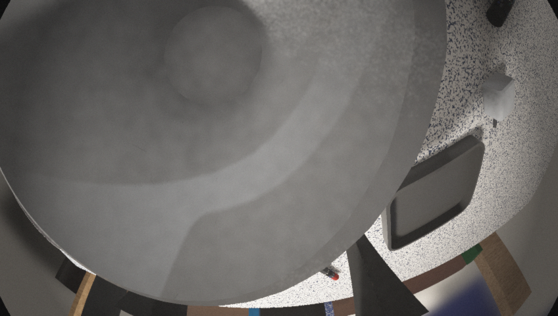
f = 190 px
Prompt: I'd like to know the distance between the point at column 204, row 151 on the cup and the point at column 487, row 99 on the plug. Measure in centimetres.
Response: Roughly 22 centimeters.

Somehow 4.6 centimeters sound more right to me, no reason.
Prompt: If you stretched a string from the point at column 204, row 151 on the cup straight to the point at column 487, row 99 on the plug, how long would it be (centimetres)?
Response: Roughly 22 centimeters.

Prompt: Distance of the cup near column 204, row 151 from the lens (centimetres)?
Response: Roughly 6.8 centimeters.

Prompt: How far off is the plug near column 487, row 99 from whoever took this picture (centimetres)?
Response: Roughly 9.3 centimeters.

